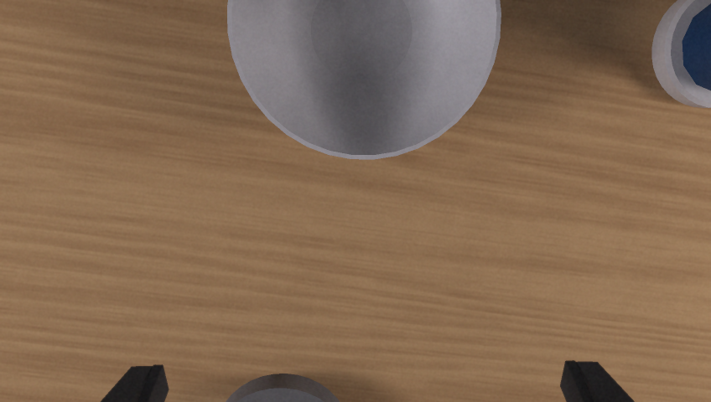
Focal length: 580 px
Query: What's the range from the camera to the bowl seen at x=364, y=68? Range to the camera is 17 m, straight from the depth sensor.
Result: I think there's been a mix-up: it looks like 16.9 inches, not 17 m.
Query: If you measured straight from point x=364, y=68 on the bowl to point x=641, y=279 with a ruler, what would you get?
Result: 11.1 inches
